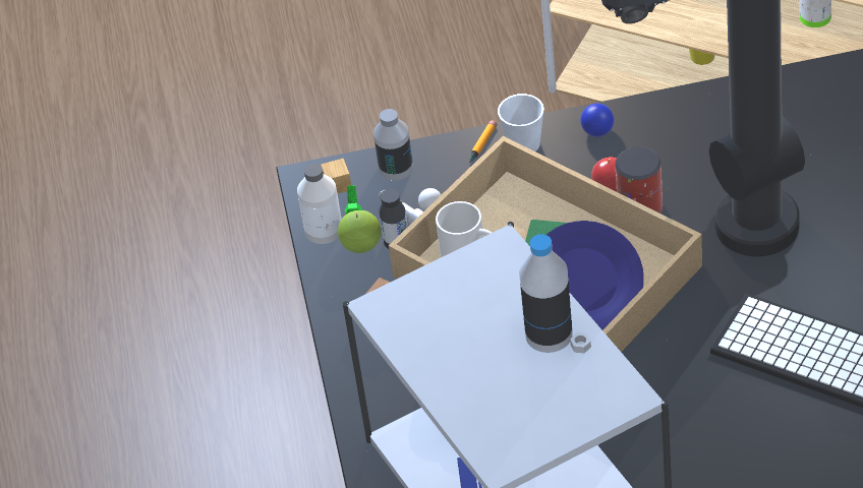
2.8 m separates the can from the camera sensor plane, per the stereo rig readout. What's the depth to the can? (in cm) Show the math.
Distance = 280.0 cm, as given
No estimate is needed, so the answer is 280.0 cm.
